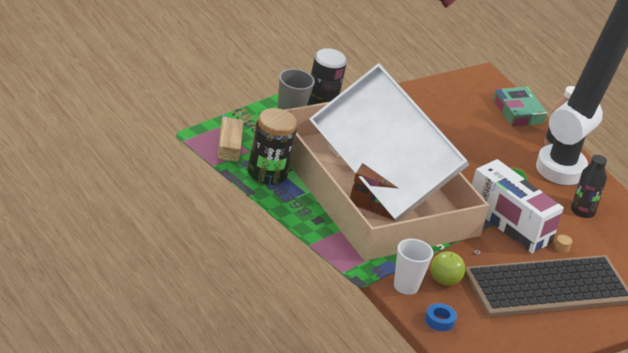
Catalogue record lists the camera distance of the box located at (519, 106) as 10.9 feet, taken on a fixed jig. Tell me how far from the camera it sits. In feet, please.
10.9 feet
